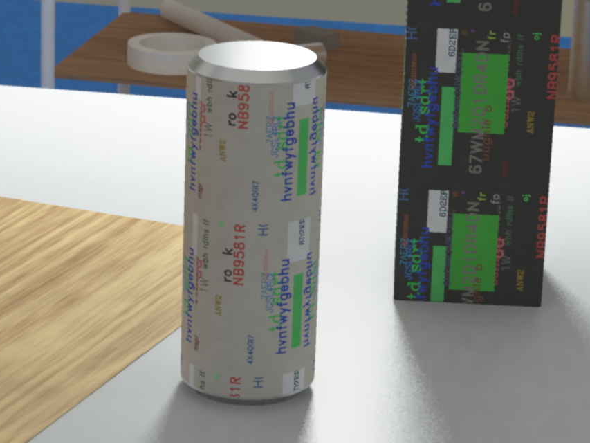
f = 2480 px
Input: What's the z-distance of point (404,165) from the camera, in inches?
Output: 41.8
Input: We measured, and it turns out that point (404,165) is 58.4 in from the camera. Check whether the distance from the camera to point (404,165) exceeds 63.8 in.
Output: Nope
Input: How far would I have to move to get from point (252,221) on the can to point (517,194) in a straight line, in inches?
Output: 9.5
